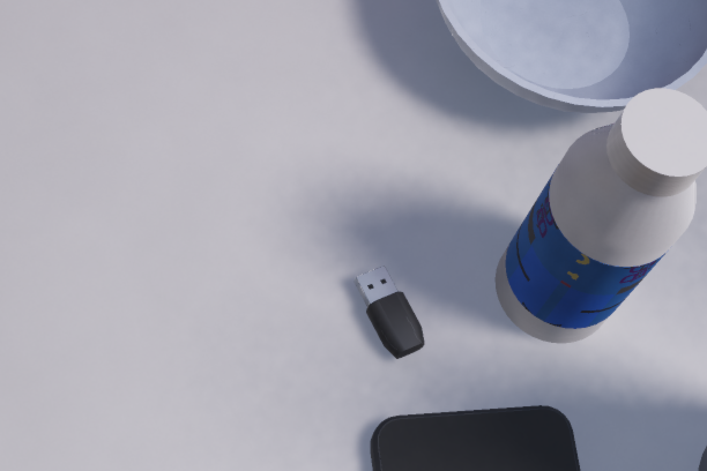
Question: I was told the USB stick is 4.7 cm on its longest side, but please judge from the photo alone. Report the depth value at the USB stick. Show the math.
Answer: Real size ≈ 3.4 cm
Edge pixels: (368, 271), (411, 352)
Size in the image = √((411 − 368)² + (352 − 271)²) = 92 px
Focal length ≈ 1350 px
Distance from the camera = focal length × real size / size in the image = 1350 × 3.4 / 92 = 49.9 cm
